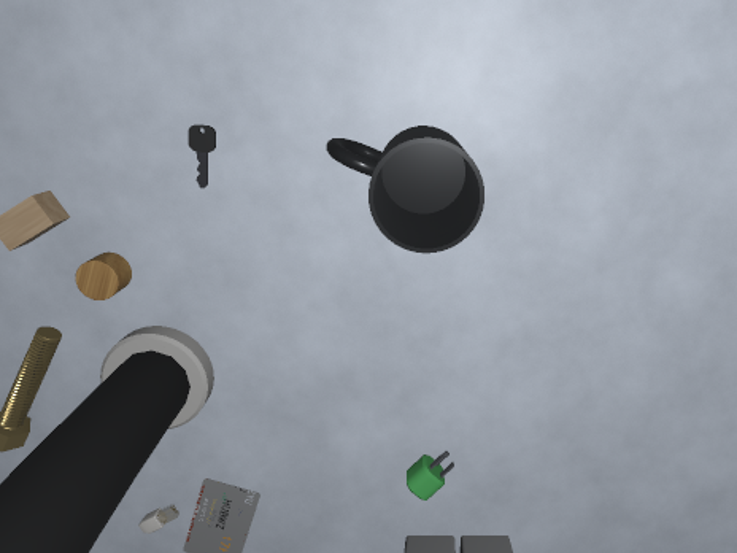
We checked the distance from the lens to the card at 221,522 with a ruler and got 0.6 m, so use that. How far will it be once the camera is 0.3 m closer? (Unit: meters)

Going by the figure you gave, it's 0.3 m.

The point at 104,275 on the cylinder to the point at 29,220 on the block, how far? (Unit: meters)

I get 0.068 m.

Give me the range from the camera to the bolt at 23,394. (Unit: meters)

0.545 m from the camera.

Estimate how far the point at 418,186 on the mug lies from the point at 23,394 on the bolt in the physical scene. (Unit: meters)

0.375 m

